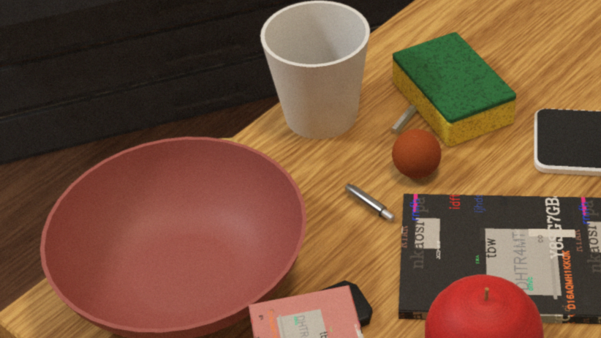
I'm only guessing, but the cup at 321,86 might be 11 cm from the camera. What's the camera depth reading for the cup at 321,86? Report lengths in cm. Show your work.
True span: about 7.9 cm
Edges: (274, 83), (365, 54)
Apparent span = sqrt((365 - 274)^2 + (83 - 54)^2) = 96 px
Focal length: about 1100 px
Depth = focal length * true span / apparent span = 1100 * 7.9 / 96 = 90.5 cm
